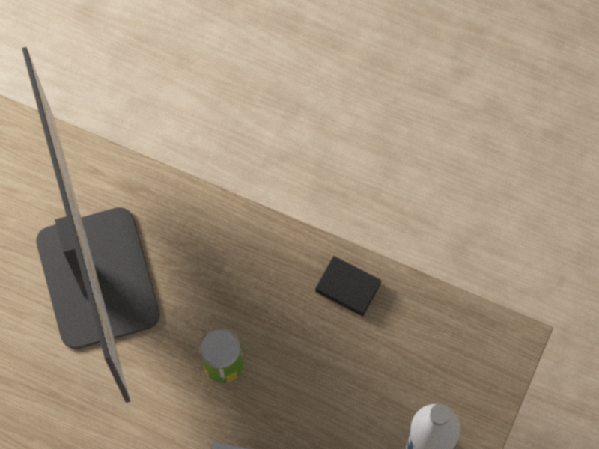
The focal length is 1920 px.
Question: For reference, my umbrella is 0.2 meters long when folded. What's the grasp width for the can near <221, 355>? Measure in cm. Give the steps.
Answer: Distance ~ 307.2 cm
Endpoints: (201, 360), (240, 350)
Apparent size = sqrt((240 - 201)**2 + (360 - 350)**2) = 40 px
Actual size = distance * apparent size / focal length = 307.2 * 40 / 1920 = 6.4 cm
